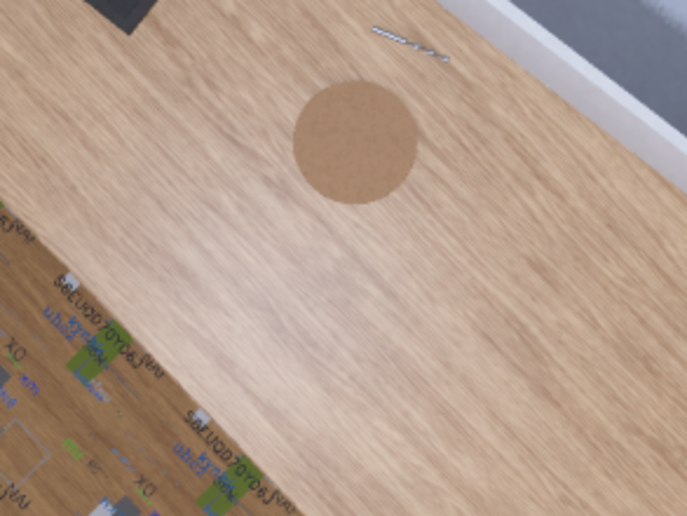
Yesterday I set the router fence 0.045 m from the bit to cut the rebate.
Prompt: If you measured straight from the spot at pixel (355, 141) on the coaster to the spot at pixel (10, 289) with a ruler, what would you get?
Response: about 1.04 m

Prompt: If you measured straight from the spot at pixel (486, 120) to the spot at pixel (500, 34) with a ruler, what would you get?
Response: about 0.12 m

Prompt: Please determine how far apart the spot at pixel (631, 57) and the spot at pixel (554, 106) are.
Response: about 0.07 m

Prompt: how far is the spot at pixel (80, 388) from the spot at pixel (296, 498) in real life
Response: about 0.98 m

